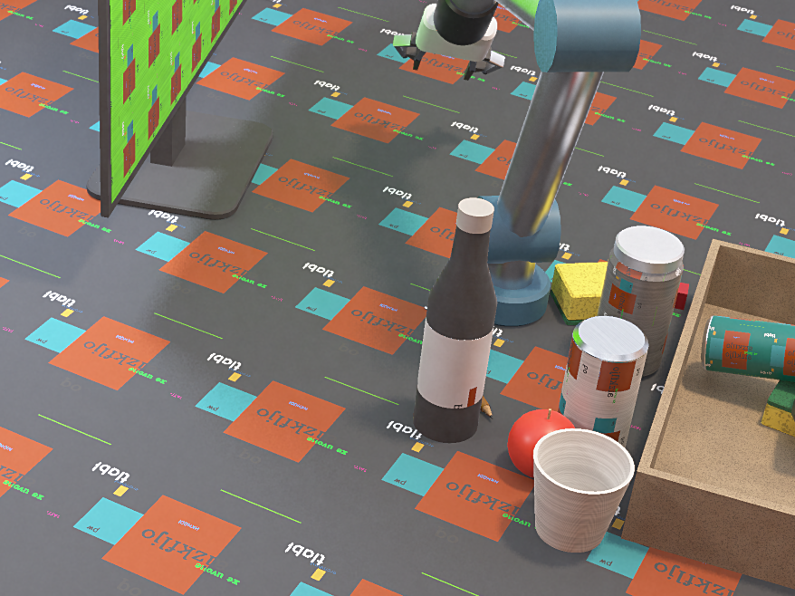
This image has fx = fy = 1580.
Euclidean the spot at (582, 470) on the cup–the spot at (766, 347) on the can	0.24 m
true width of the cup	0.07 m
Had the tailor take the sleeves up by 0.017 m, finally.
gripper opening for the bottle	0.06 m
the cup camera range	1.35 m
